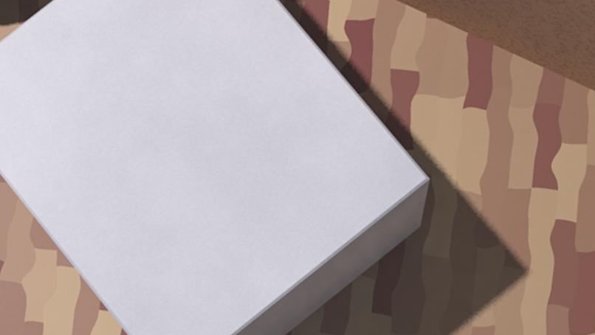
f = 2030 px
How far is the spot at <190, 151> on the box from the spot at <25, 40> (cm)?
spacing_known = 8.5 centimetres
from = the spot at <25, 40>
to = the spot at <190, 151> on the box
8.5 centimetres
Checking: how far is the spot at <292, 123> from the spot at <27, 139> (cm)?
~11 centimetres
